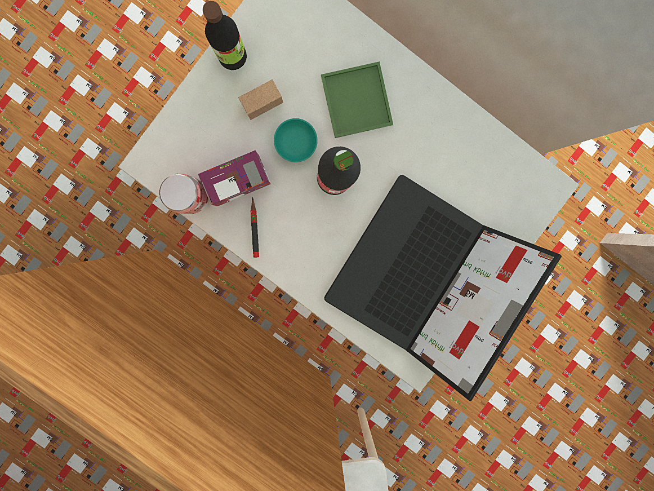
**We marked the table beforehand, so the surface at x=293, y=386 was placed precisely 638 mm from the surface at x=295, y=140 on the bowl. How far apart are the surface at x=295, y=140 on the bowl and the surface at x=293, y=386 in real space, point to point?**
638 mm

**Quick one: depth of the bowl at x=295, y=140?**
845 mm

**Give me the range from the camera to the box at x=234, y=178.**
788 mm

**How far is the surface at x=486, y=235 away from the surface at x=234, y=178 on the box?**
418 mm

